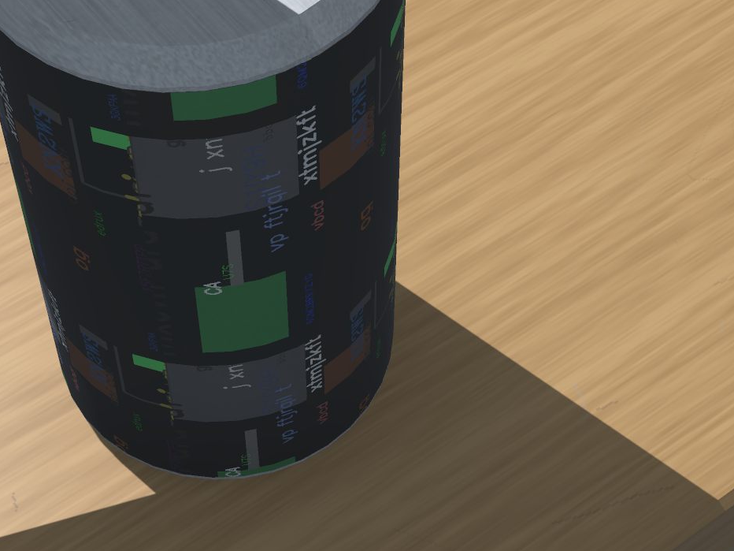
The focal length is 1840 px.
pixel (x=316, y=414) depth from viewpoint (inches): 13.3
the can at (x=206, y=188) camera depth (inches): 10.7
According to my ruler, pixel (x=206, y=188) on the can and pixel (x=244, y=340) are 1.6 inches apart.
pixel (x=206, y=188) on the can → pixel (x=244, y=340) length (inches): 1.6
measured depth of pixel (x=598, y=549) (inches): 12.8
